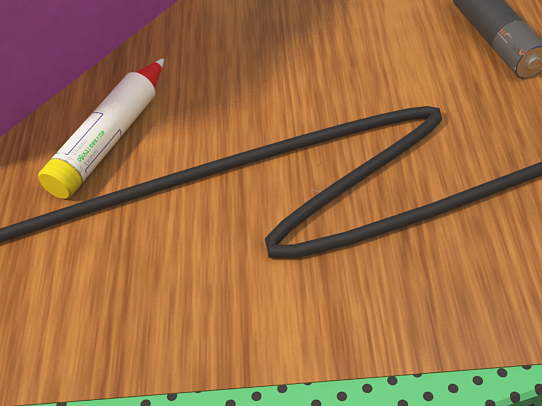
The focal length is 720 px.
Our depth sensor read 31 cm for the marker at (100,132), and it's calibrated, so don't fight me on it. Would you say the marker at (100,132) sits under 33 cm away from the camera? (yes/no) Yes
